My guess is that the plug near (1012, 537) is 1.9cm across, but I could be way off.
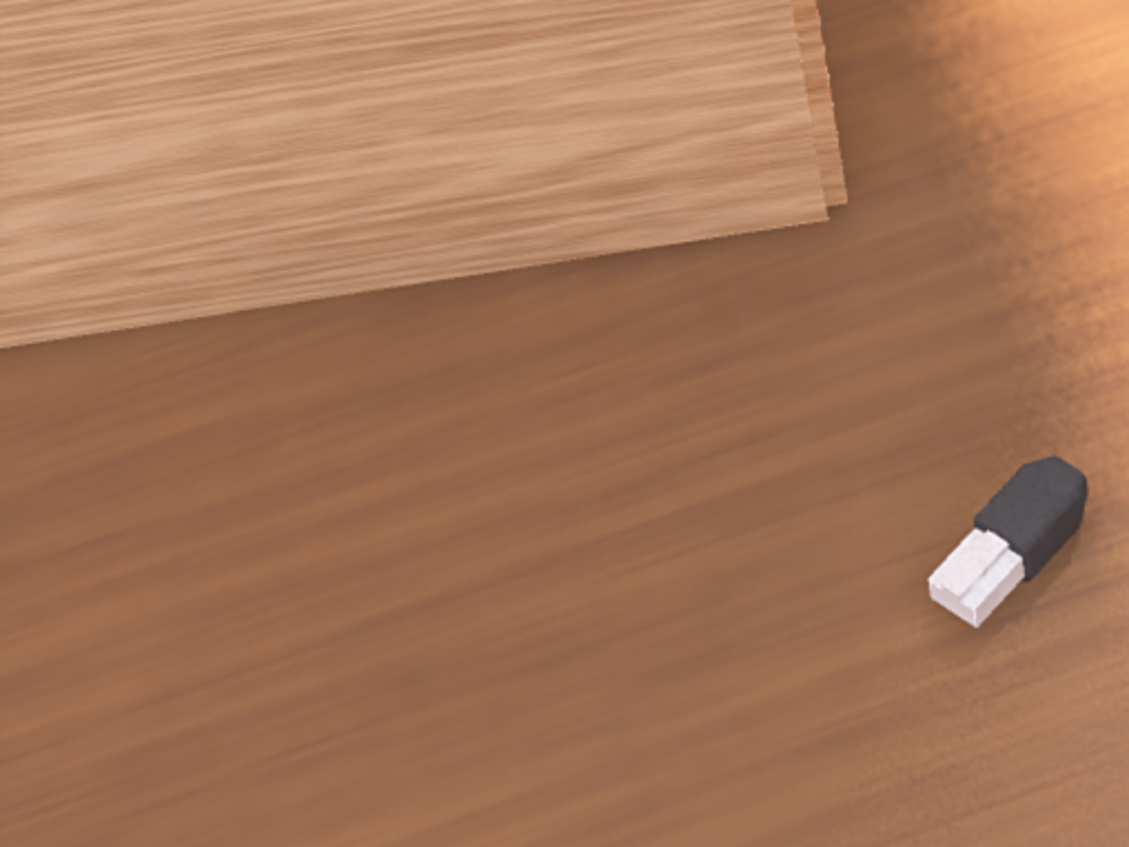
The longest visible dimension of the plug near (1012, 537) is 3.8cm.
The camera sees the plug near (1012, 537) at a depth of 93cm.
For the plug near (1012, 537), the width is 1.6cm.
